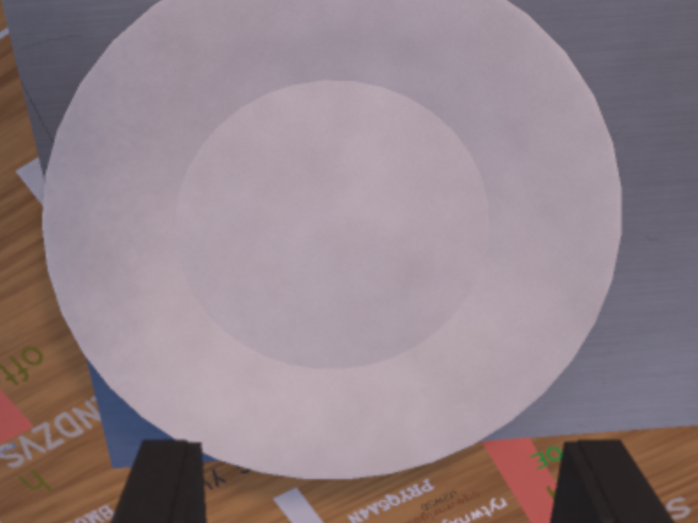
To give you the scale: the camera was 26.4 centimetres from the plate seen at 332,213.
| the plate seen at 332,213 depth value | 26.4 centimetres |
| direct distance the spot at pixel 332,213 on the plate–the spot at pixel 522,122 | 7.1 centimetres |
